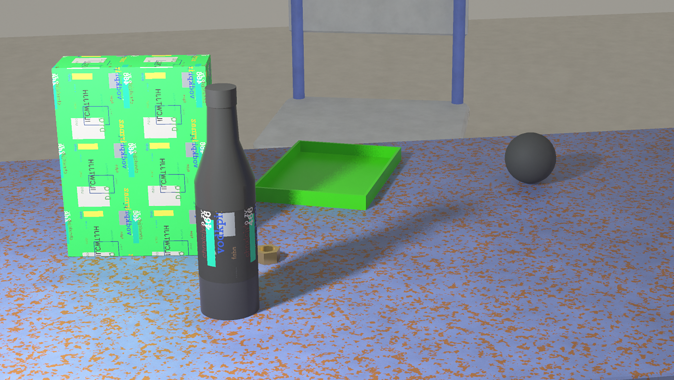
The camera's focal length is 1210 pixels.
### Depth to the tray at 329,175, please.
1627 millimeters

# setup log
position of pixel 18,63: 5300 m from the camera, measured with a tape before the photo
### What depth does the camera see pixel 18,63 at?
I think there's been a mix-up: it looks like 5319 millimeters, not 5300 m.

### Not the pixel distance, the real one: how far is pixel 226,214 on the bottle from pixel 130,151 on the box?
208 millimeters

